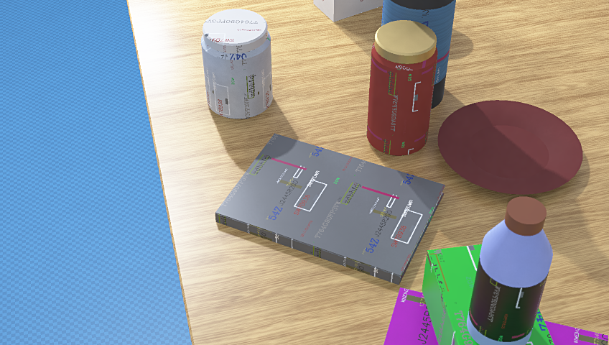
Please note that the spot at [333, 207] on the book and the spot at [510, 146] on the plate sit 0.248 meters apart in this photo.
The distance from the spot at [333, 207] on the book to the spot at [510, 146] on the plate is 0.248 meters.
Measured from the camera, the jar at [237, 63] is 1.059 meters away.
